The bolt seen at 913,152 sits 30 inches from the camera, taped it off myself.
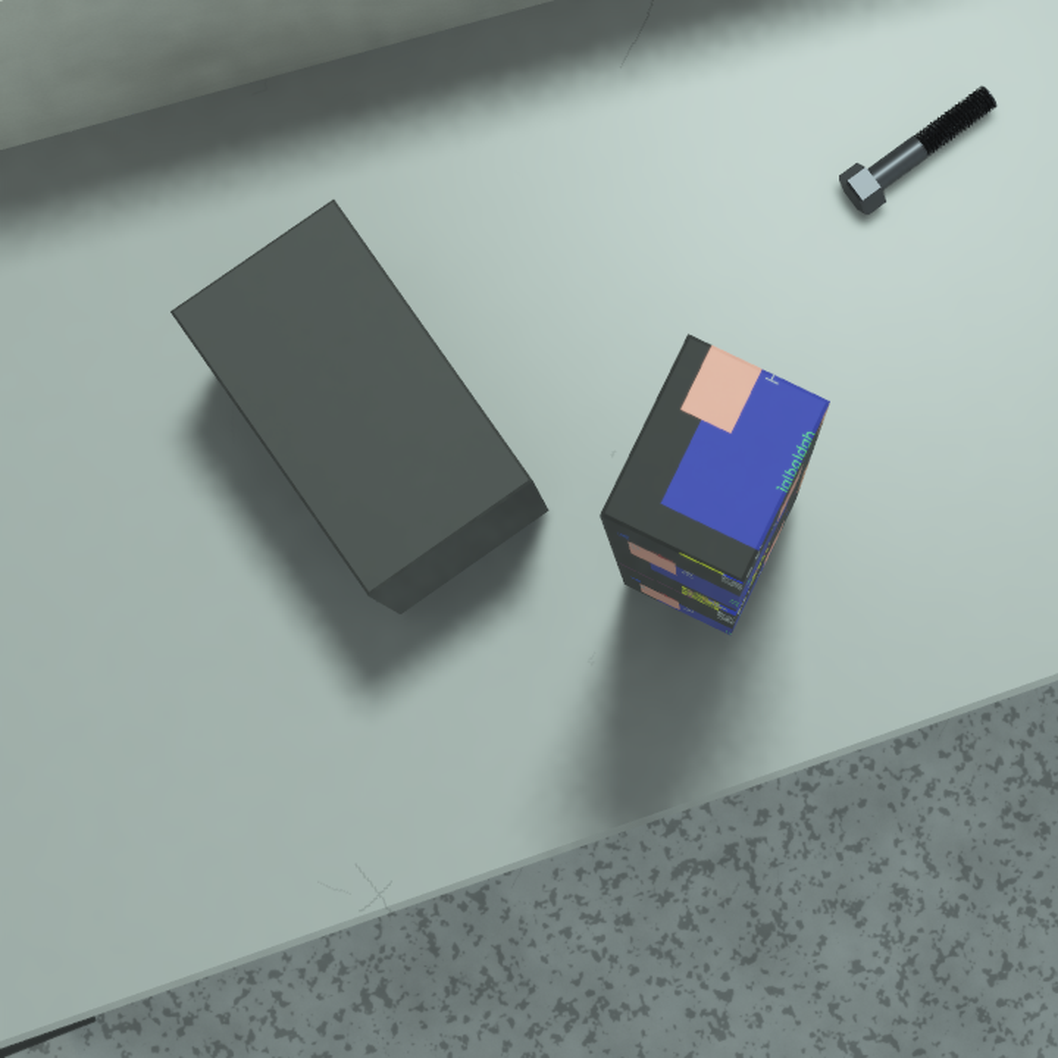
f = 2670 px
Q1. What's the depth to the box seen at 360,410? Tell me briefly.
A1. The depth is 27 inches.

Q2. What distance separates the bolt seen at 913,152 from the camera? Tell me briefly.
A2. The depth is 30 inches.

